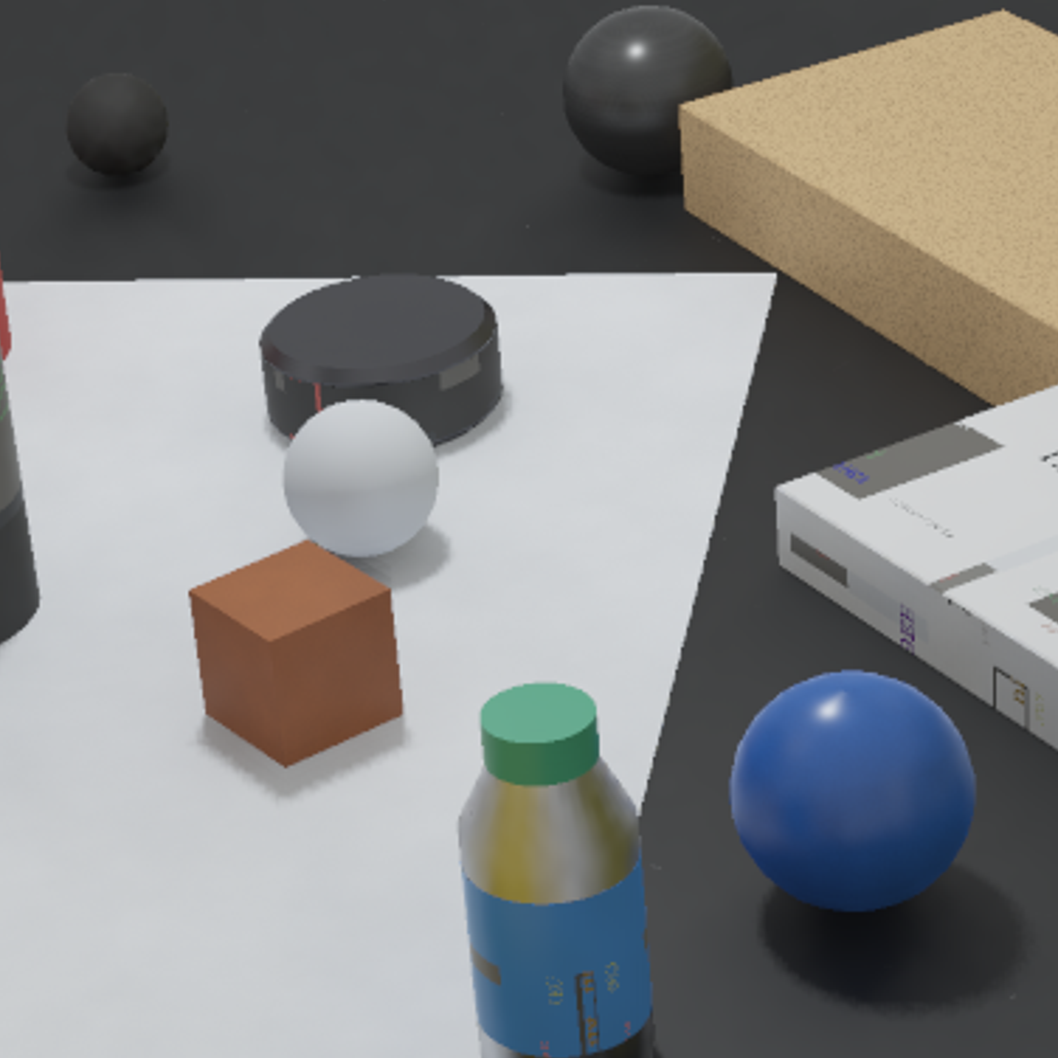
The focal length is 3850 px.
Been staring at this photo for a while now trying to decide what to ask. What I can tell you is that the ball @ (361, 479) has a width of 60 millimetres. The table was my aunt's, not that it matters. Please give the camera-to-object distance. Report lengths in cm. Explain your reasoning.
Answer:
Physical size ≈ 6.0 cm (as stated)
Edges: (306, 424), (416, 534)
Size in the image = √((416 - 306)² + (534 - 424)²) = 156 px
Depth = focal length × physical size / size in the image = 3850 × 6.0 / 156 = 148.1 cm
